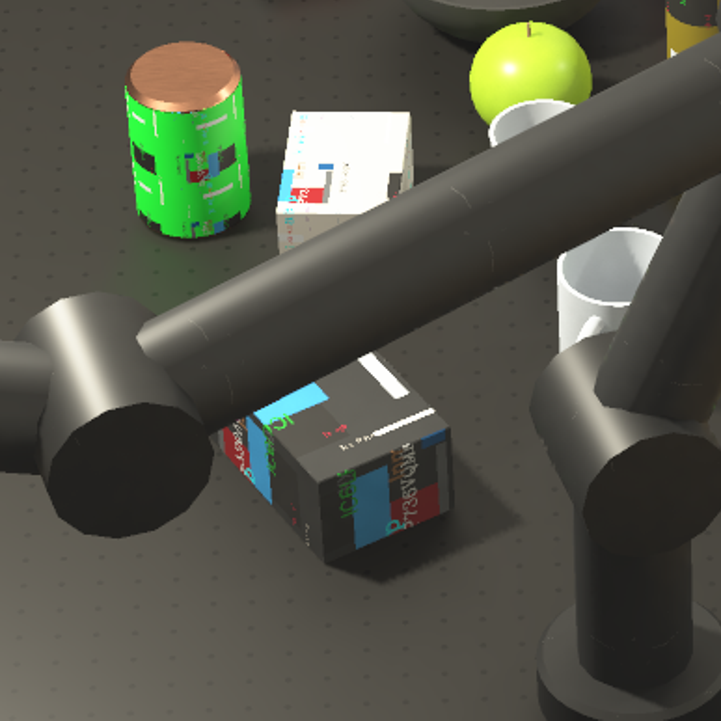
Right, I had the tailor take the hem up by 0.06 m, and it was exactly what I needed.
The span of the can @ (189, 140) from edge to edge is 0.07 m.
